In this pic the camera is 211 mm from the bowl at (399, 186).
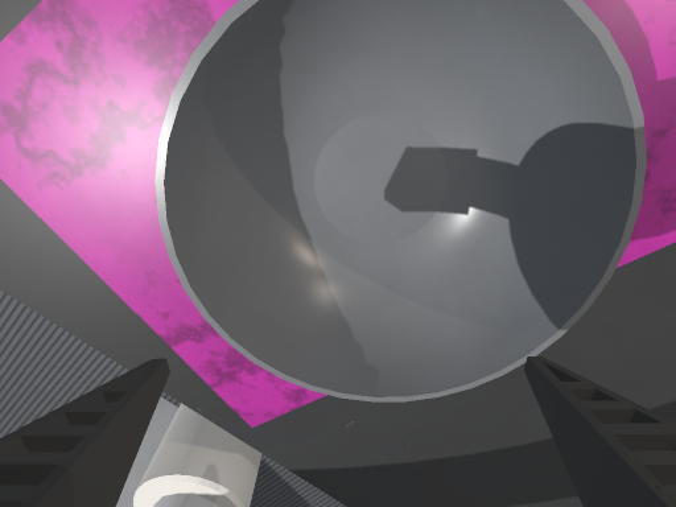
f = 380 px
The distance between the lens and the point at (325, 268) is 225 mm.
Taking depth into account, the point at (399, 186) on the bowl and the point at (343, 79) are 63 mm apart.
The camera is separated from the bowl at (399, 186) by 211 mm.
